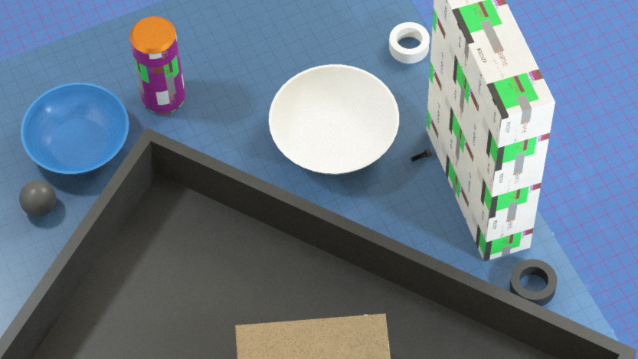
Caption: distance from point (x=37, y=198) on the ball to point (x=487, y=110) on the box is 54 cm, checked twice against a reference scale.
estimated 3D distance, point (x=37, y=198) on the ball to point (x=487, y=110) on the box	54 cm
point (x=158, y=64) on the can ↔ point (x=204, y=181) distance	14 cm
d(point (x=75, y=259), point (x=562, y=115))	139 cm
